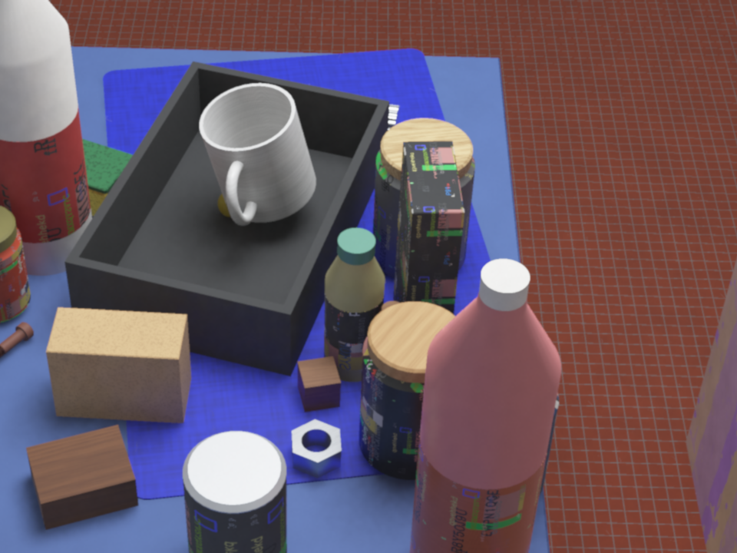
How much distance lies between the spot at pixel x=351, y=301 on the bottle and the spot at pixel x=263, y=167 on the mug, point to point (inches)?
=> From the spot at pixel x=351, y=301 on the bottle to the spot at pixel x=263, y=167 on the mug it is 7 inches.
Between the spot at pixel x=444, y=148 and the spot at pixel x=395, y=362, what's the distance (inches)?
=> From the spot at pixel x=444, y=148 to the spot at pixel x=395, y=362 it is 7.8 inches.
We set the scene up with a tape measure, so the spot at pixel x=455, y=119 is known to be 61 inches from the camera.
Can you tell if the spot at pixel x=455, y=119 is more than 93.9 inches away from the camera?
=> no
